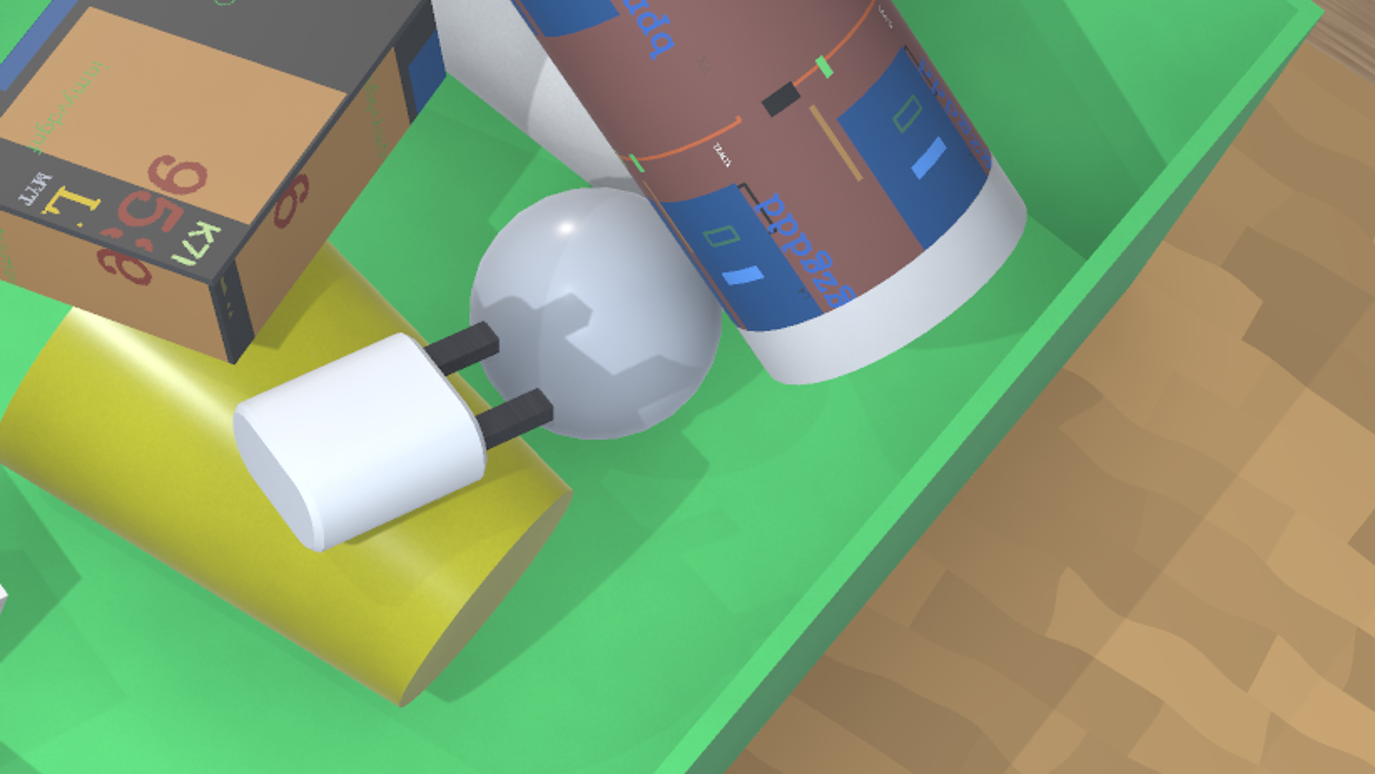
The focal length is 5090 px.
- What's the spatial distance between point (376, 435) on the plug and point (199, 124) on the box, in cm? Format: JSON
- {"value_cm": 7.3}
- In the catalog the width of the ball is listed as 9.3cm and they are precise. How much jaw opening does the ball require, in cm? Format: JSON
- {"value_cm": 9.3}
